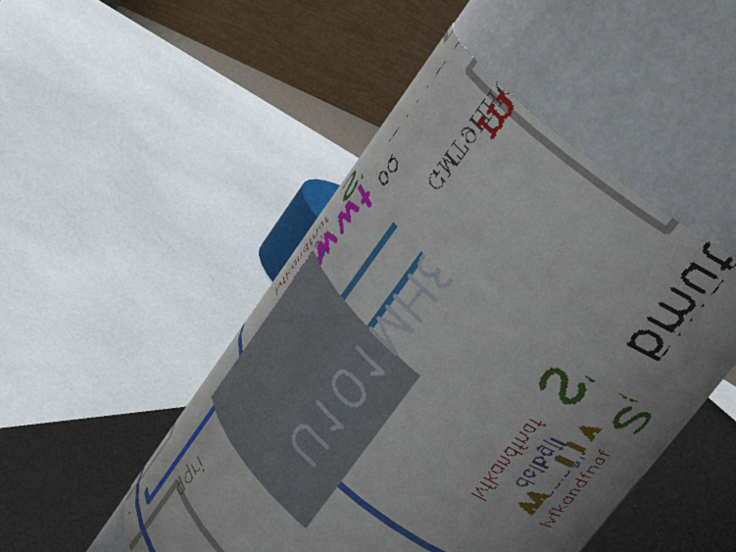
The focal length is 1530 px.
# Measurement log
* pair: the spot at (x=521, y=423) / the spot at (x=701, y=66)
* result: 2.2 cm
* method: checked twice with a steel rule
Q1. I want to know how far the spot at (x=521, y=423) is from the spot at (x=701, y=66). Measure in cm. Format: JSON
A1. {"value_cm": 2.2}

